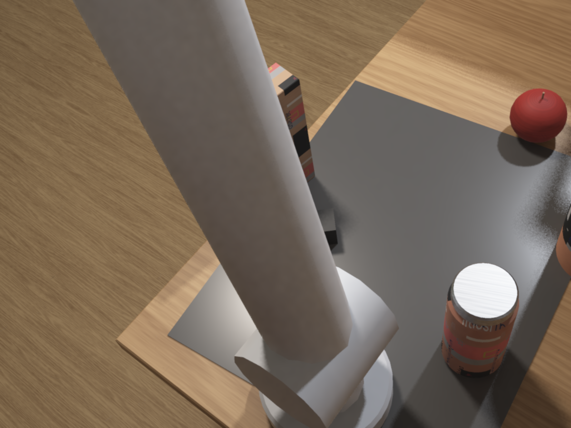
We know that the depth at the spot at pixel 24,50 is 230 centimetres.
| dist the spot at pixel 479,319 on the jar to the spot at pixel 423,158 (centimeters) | 32.8 |
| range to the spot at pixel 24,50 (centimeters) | 230 |
